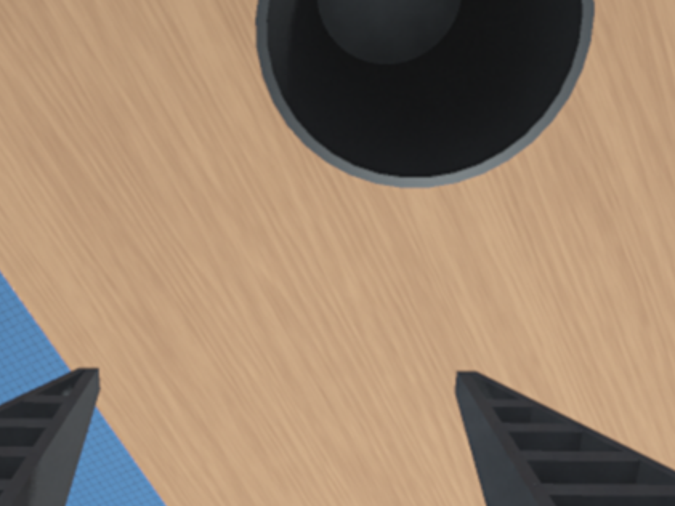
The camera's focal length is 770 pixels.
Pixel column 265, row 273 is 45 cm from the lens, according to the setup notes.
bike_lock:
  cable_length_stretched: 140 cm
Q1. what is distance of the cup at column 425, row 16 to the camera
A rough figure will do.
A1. 39 cm

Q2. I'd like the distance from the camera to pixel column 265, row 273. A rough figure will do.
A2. 45 cm

